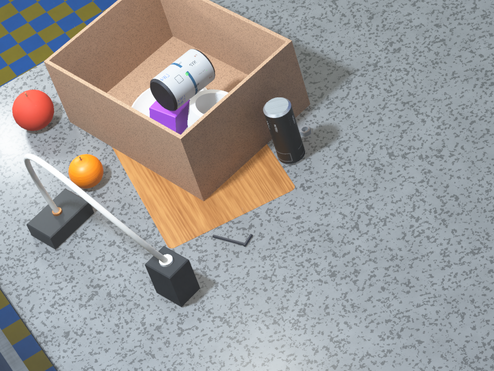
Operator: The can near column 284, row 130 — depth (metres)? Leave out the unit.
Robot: 3.21
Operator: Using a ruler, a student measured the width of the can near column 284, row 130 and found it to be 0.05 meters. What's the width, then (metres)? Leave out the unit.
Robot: 0.05
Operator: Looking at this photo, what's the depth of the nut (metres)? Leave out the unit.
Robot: 3.16
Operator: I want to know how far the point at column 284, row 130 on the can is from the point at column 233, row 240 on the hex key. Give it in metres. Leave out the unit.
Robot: 0.22
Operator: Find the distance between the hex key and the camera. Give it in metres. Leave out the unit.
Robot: 3.01
